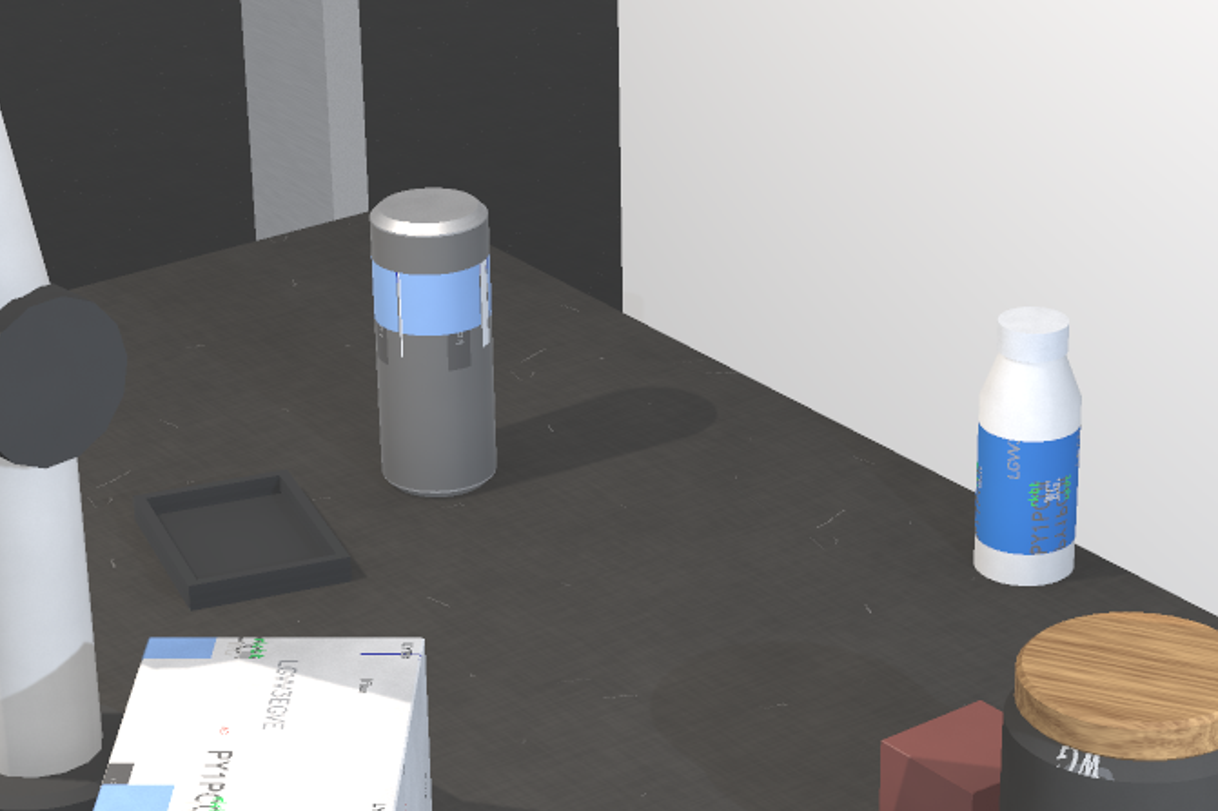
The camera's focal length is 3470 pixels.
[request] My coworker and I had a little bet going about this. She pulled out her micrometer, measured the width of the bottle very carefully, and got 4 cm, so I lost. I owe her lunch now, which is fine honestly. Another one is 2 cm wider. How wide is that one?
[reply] 6 cm
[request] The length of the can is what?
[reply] approximately 13 cm
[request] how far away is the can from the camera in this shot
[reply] approximately 148 cm
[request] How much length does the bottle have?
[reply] approximately 11 cm
